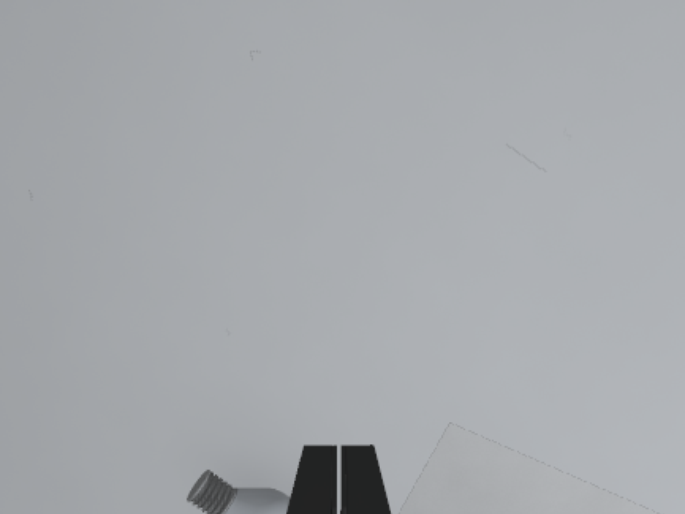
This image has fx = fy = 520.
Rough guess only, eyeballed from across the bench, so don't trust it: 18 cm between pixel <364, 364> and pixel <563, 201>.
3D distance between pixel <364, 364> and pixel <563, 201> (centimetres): 10
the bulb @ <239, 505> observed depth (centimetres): 19.5
